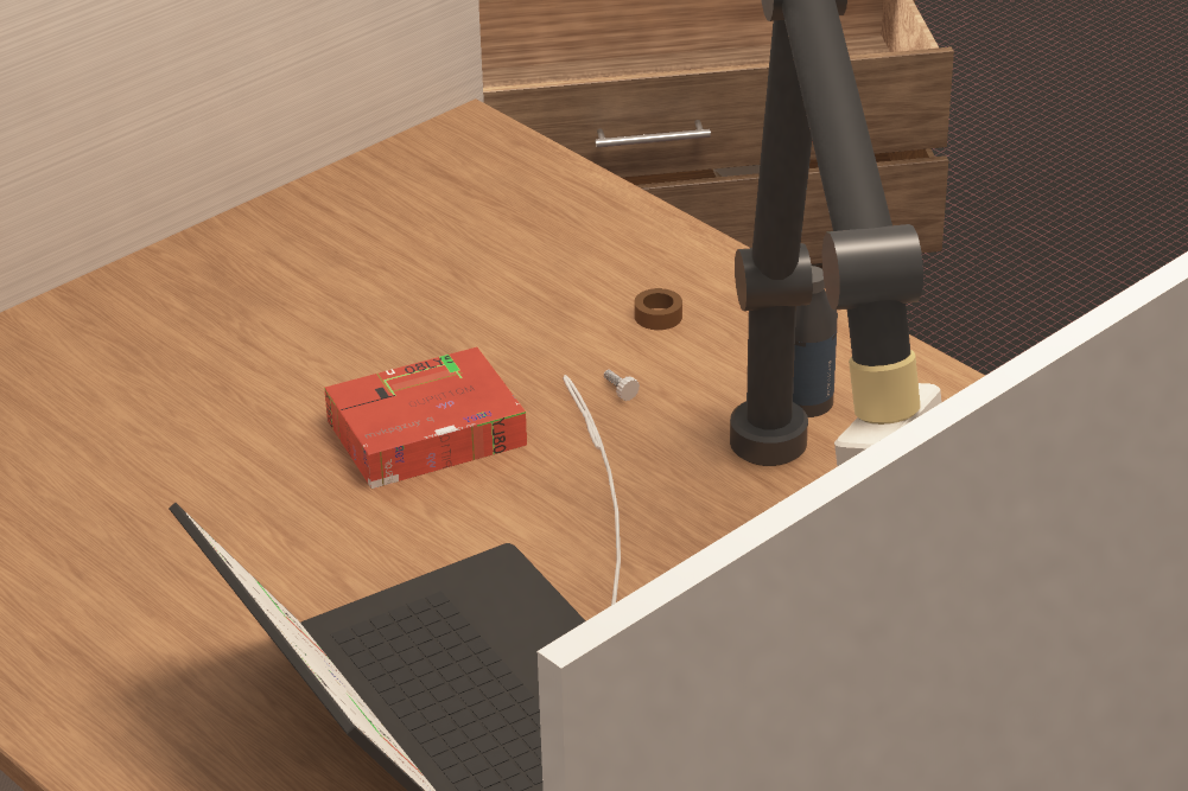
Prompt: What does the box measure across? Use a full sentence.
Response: The span of the box from edge to edge is 0.17 m.

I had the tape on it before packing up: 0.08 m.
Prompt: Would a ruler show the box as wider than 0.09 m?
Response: no

